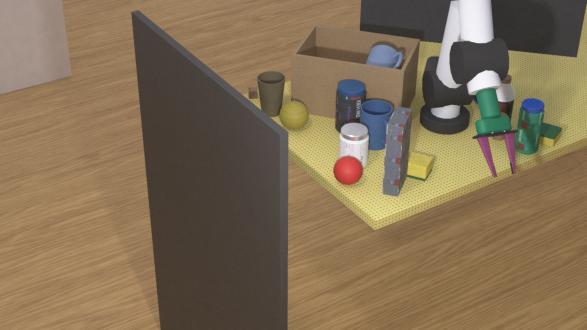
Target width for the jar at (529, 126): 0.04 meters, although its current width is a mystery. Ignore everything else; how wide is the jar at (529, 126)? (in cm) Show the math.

Distance ≈ 238.9 cm
Edge pixels: (517, 124), (541, 128)
Size in pixels = √((541 - 517)² + (128 - 124)²) = 24 px
Focal length ≈ 960 px
Real size = distance · size in pixels / focal length = 238.9 · 24 / 960 = 6.0 cm
